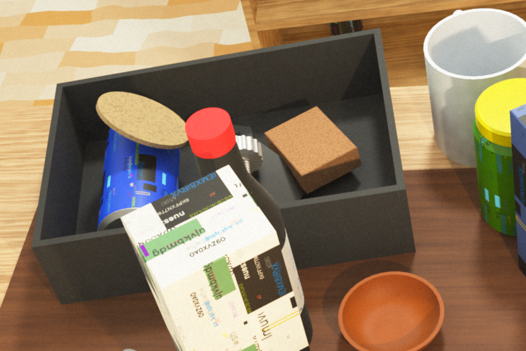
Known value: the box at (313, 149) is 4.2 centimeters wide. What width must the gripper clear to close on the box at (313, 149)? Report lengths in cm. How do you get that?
Actual span ≈ 4.2 cm (as stated)
Answer: 4.2 cm
